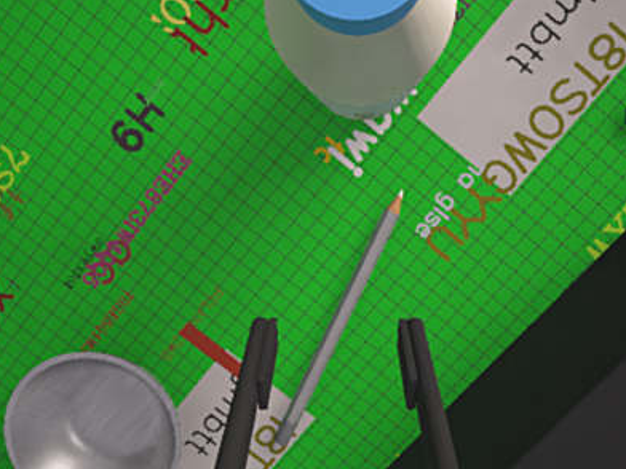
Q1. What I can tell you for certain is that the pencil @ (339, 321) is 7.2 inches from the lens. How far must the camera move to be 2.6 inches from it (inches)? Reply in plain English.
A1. That comes to 4.6 inches.

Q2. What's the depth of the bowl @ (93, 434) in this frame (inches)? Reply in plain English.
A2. The z-distance from the camera to the bowl @ (93, 434) is 8.1 inches.

